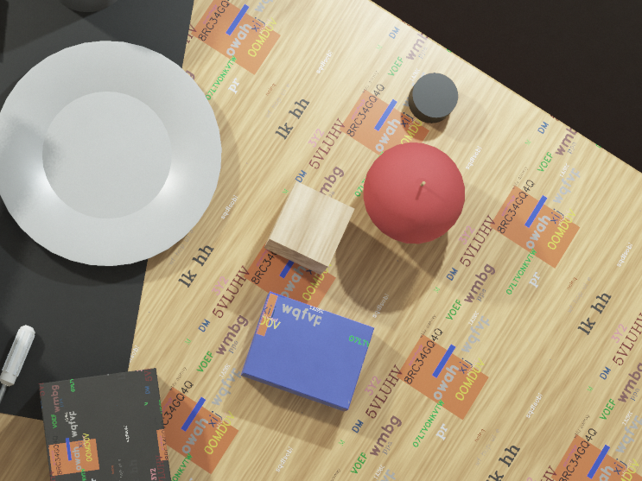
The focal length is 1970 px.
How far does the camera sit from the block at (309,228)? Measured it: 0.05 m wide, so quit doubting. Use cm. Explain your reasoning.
Physical size ≈ 5.0 cm (as stated)
Edges: (279, 214), (339, 242)
Apparent size = √((339 − 279)² + (242 − 214)²) = 66 px
Depth = focal length × physical size / apparent size = 1970 × 5.0 / 66 = 149.2 cm
